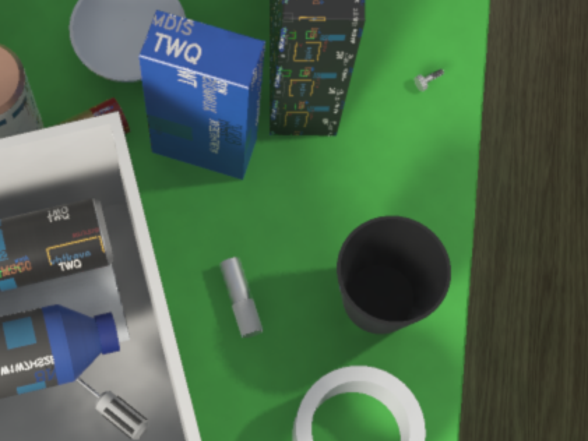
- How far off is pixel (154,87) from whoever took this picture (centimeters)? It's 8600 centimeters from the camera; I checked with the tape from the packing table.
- It looks closer to 90.2 centimeters, so I'd double-check that 8600 centimeters.
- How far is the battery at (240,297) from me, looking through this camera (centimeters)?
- 97.9 centimeters
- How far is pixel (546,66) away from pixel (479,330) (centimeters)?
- 42.5 centimeters
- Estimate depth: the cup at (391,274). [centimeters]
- 100.8 centimeters
